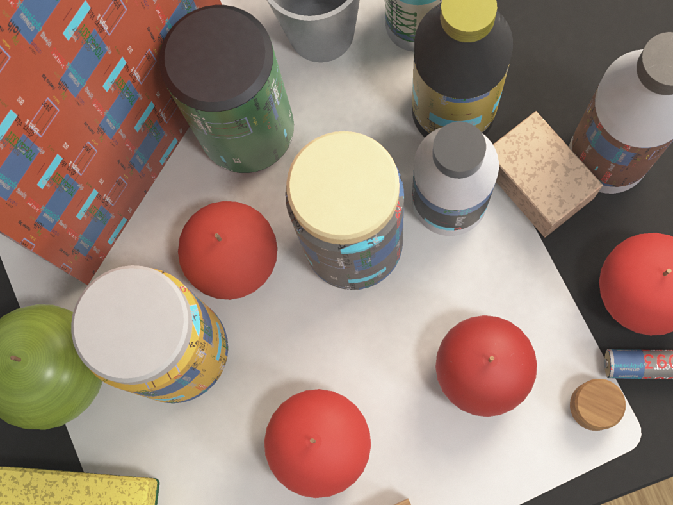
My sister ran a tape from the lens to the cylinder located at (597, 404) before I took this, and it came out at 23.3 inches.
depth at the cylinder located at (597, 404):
23.3 inches
